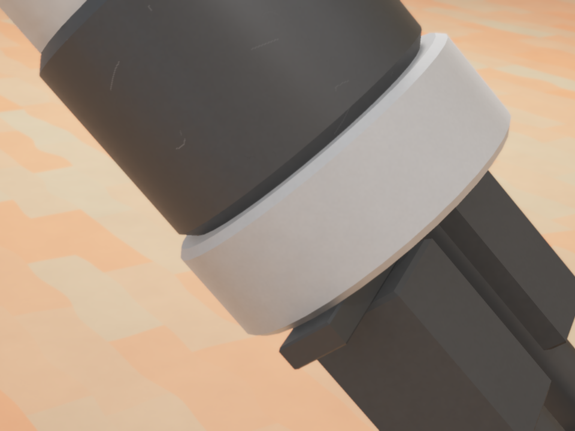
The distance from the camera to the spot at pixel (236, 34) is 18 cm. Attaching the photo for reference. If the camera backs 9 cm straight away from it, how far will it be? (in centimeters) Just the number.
27
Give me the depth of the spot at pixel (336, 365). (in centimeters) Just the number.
20.6
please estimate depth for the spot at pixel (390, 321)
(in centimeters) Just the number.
19.5
